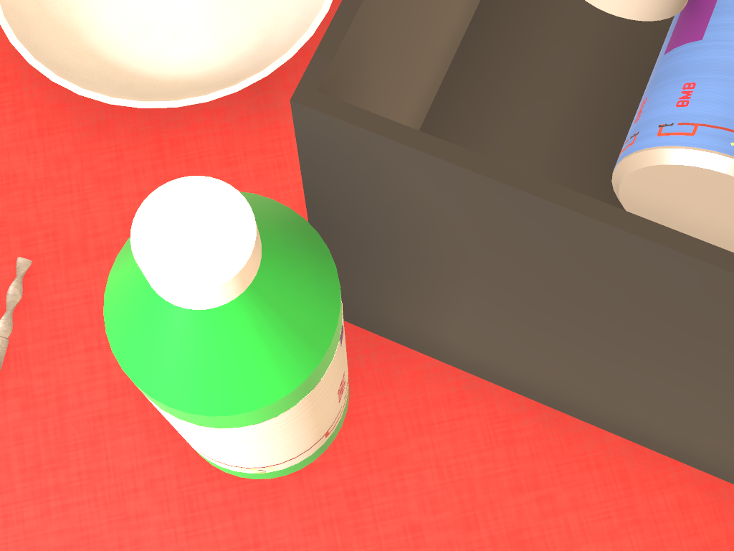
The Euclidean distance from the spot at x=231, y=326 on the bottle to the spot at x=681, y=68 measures 21 centimeters.
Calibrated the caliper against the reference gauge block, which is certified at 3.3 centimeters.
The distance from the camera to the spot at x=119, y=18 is 45 centimeters.
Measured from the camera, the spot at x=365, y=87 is 30 centimeters away.
